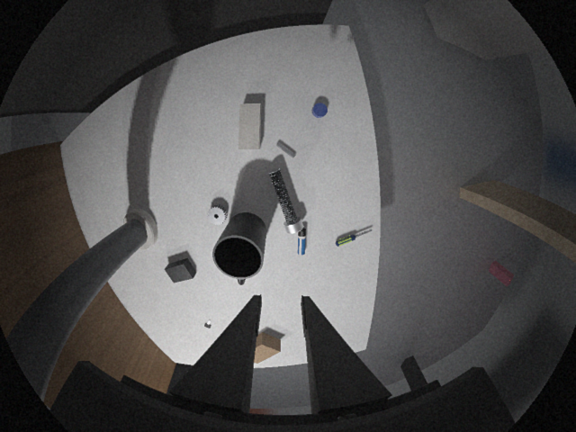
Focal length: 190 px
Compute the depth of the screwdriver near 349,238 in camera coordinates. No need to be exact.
0.34 m

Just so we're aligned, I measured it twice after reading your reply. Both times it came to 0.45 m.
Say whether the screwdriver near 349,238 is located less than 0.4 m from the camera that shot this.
No

